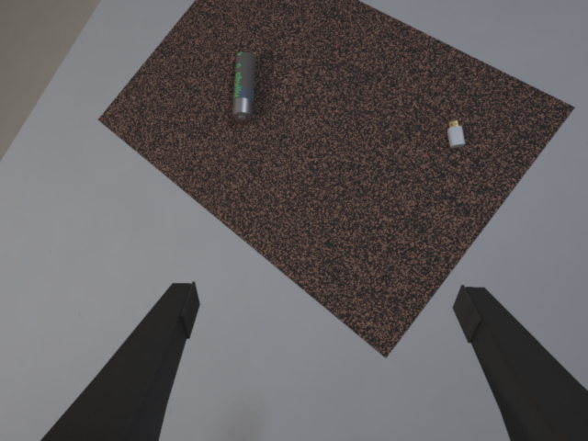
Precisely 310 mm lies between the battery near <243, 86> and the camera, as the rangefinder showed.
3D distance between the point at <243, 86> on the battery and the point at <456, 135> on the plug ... 183 mm
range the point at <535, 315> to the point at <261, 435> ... 217 mm
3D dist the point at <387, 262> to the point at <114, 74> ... 333 mm
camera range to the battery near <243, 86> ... 310 mm
